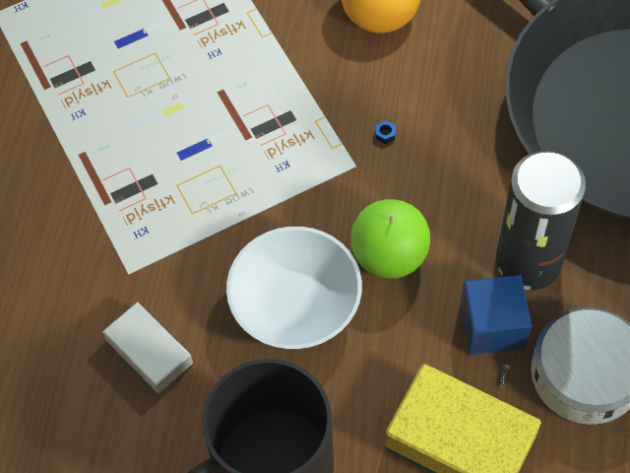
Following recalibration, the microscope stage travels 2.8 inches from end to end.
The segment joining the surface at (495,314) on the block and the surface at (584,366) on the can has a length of 3 inches.
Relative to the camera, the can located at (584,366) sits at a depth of 40.1 inches.
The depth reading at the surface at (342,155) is 45.2 inches.
